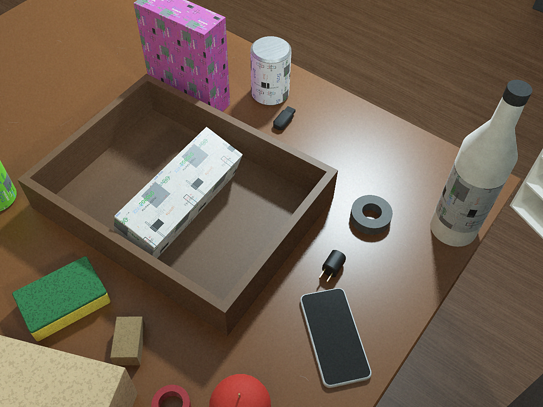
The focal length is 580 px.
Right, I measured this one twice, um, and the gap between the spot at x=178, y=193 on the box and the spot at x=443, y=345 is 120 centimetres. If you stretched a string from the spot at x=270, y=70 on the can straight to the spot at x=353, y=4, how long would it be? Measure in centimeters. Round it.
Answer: 195 centimetres
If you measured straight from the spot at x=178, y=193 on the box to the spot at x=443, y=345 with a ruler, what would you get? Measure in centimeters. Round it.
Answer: 120 centimetres
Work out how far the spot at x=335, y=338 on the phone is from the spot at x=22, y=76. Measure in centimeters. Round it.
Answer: 84 centimetres
